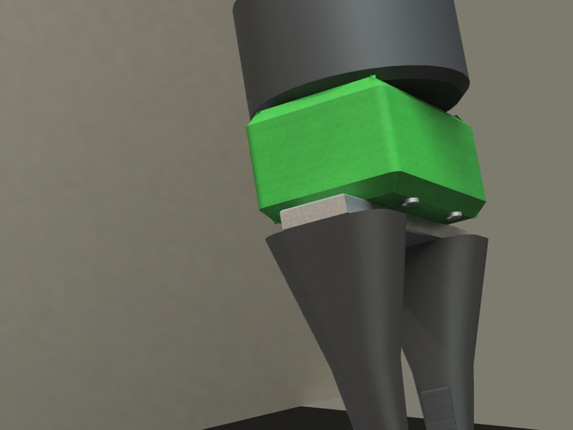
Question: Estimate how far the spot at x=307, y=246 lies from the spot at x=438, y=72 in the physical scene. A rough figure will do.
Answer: 3 inches

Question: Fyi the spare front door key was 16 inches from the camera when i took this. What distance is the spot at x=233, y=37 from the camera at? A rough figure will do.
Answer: 199 inches

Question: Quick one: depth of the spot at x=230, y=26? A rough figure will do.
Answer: 198 inches

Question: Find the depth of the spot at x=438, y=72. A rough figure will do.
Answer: 16 inches

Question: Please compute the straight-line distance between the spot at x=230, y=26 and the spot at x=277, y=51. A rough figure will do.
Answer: 184 inches

